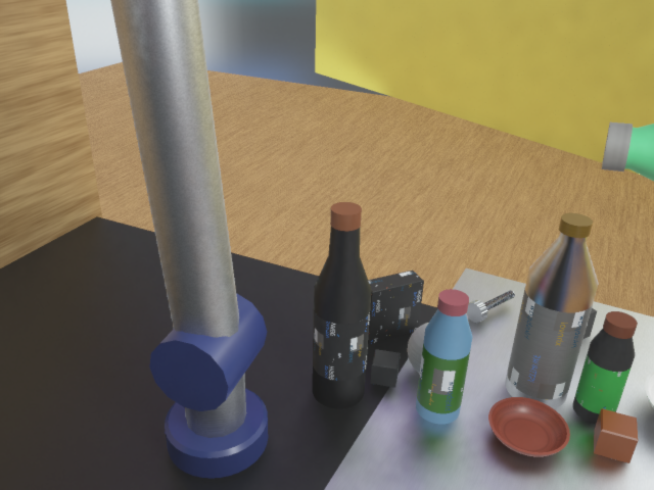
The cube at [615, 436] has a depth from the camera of 61 centimetres.
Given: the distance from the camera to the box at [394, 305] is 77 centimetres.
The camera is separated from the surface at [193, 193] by 48 centimetres.
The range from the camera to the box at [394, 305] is 77 centimetres.
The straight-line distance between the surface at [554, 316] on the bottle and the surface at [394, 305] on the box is 20 centimetres.
